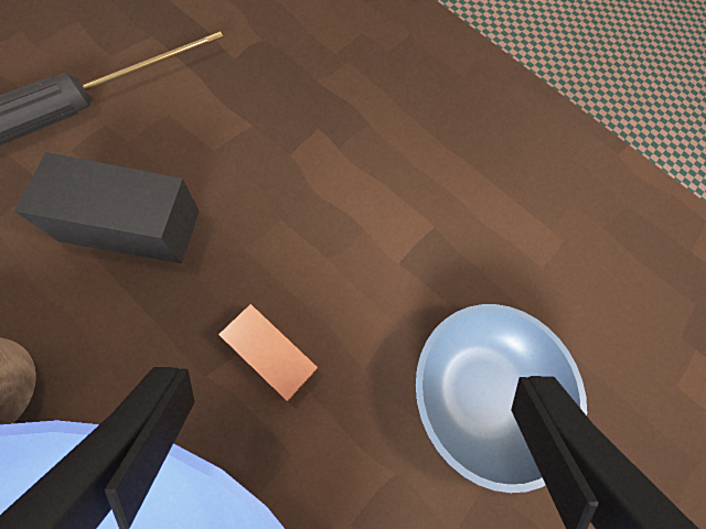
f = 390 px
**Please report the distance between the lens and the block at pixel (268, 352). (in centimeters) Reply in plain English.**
The block at pixel (268, 352) sits 17.4 centimetres from the camera.

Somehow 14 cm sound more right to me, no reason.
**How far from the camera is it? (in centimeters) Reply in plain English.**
Relative to the camera, the block at pixel (268, 352) sits at a depth of 17.4 centimetres.

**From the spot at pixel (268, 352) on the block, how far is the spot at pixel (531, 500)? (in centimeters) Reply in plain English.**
In the real scene, the spot at pixel (268, 352) on the block and the spot at pixel (531, 500) are separated by 13.7 centimetres, point to point.

